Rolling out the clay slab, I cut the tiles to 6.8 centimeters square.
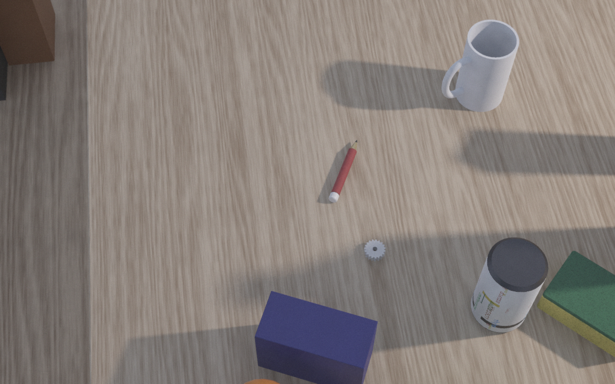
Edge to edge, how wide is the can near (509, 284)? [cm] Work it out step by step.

Distance ≈ 100.6 cm
Opposite edges: (481, 271), (535, 298)
Apparent span = √((535 − 481)² + (298 − 271)²) = 60 px
Focal length ≈ 920 px
True span = distance × apparent span ÷ focal length = 100.6 × 60 ÷ 920 = 6.6 cm
